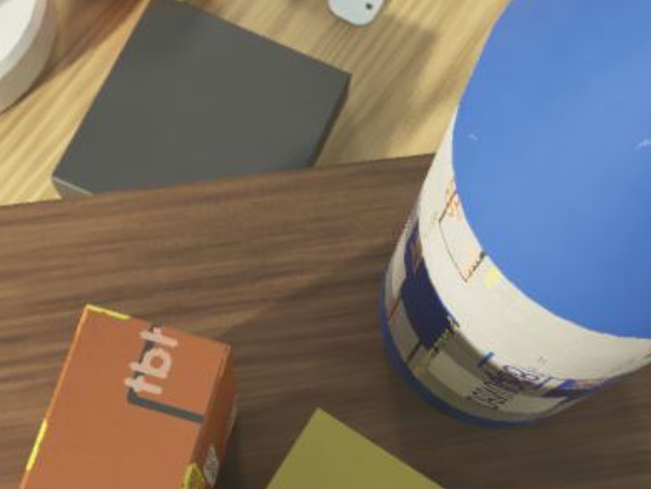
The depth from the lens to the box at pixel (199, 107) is 49.9 centimetres.
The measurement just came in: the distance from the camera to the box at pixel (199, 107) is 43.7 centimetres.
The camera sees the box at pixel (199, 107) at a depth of 43.7 centimetres.
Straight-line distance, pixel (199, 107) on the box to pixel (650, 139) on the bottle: 32.8 centimetres.
